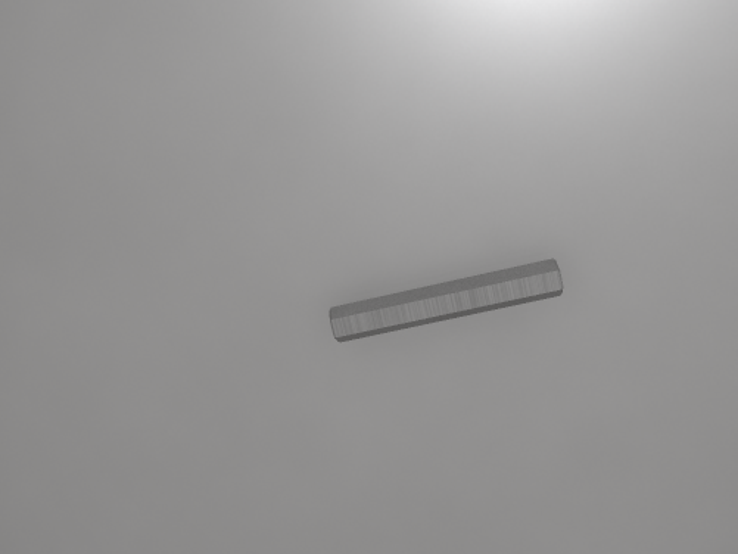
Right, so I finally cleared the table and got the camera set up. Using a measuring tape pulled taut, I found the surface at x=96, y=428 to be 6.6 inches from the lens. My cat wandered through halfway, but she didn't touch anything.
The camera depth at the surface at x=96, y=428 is 6.6 inches.
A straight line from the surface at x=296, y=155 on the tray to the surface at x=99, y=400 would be 2.9 inches long.
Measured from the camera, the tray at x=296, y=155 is 6.1 inches away.
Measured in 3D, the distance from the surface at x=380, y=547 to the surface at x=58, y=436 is 3.2 inches.
